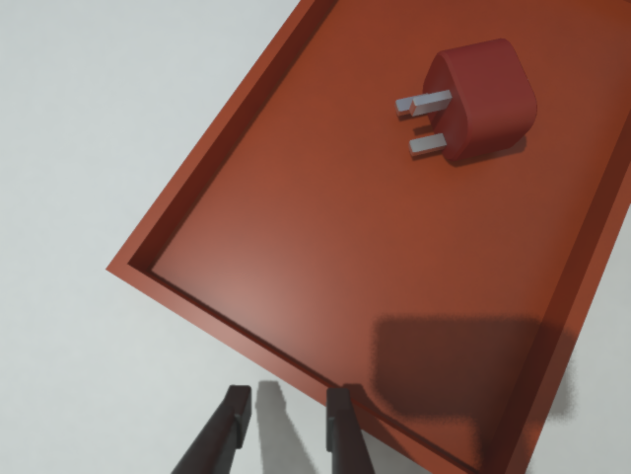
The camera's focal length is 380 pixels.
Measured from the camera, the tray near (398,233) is 17.8 centimetres away.
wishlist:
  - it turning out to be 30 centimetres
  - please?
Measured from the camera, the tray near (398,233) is 17.8 centimetres away.
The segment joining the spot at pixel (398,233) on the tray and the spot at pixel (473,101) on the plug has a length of 6.3 centimetres.
